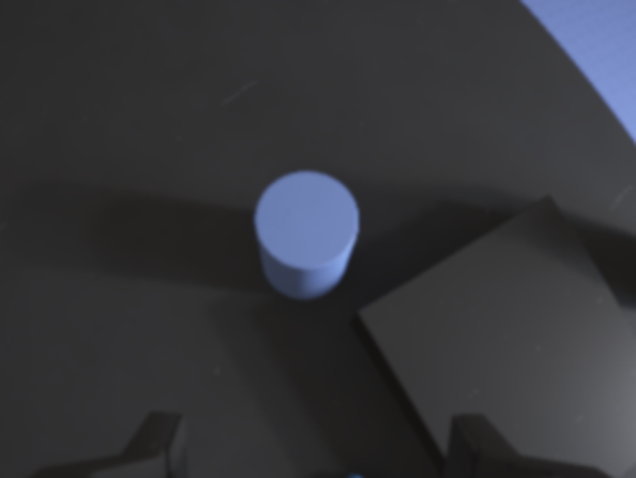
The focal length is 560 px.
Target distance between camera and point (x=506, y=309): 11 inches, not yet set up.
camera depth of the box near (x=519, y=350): 13 inches
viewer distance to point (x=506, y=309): 13 inches
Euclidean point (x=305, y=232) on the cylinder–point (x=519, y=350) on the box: 6 inches
